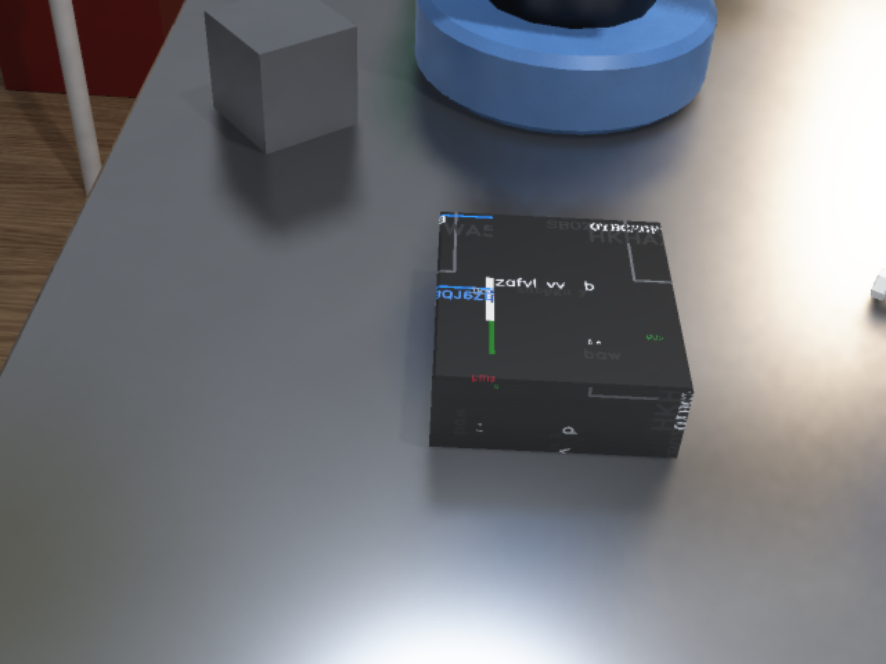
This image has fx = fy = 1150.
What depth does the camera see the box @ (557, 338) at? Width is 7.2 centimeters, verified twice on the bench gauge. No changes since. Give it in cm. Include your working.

True size ~ 7.2 cm (your figure)
Edge pixels: (435, 329), (683, 340)
Apparent size = sqrt((683 - 435)**2 + (340 - 329)**2) = 248 px
Distance from the camera = focal length * true size / apparent size = 1150 * 7.2 / 248 = 33.4 cm
